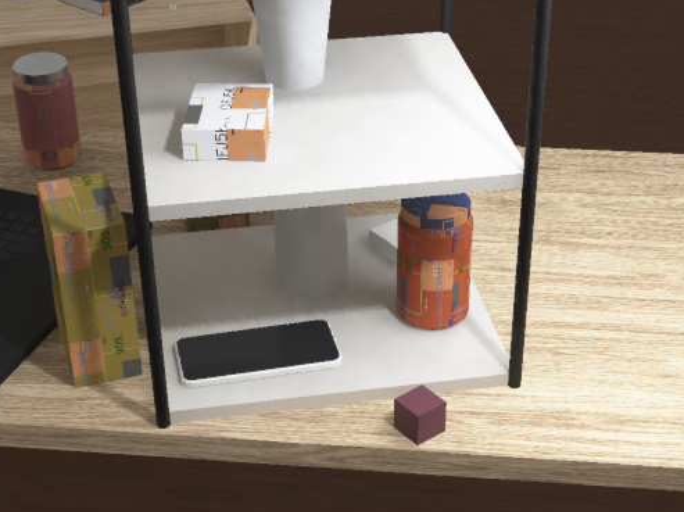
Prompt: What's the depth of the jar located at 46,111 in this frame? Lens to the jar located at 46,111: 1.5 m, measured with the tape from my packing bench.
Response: 1.5 m

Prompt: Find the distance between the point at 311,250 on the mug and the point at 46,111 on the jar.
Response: 0.41 m

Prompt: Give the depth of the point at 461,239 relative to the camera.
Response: 1.2 m

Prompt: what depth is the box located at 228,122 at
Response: 1.1 m

